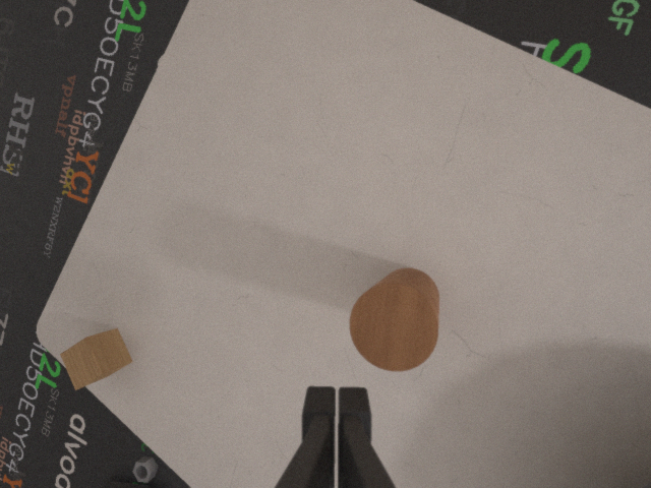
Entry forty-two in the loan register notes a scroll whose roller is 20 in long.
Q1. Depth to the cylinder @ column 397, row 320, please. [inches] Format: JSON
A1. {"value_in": 5.4}

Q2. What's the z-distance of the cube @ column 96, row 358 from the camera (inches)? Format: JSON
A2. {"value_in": 9.2}

